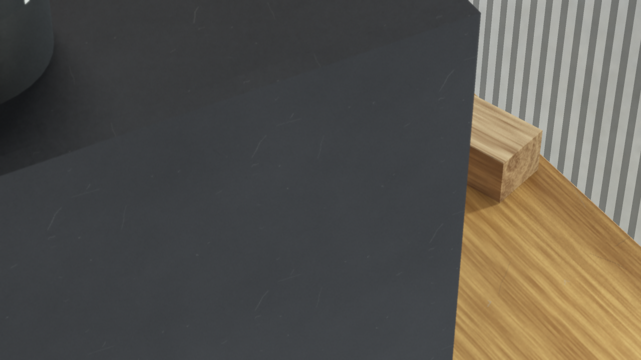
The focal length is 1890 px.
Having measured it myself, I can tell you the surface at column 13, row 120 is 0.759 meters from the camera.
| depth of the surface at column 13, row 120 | 0.759 meters |
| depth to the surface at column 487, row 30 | 1.911 meters |
